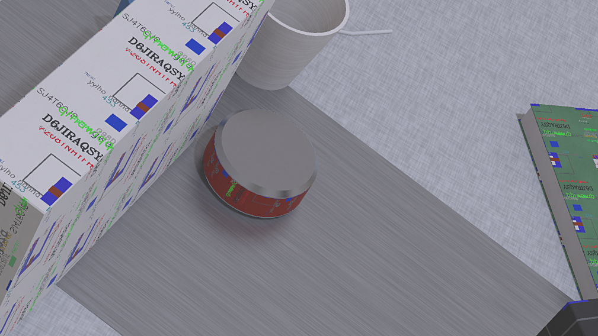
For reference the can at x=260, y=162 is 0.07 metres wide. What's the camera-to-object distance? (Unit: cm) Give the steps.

True span ≈ 7.0 cm (given)
Opposite edges: (213, 135), (307, 191)
Apparent span = √((307 - 213)² + (191 - 135)²) = 109 px
Focal length ≈ 1610 px
Depth = focal length × true span / apparent span = 1610 × 7.0 / 109 = 103.4 cm
